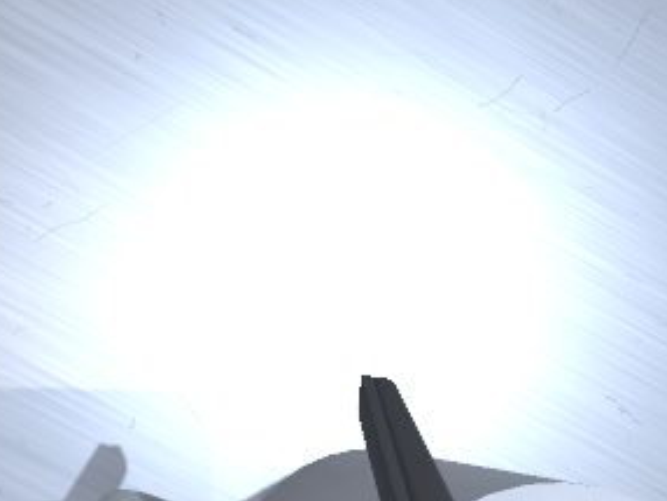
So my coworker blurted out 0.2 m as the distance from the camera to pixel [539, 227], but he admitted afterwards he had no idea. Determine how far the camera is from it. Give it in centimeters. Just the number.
23.4
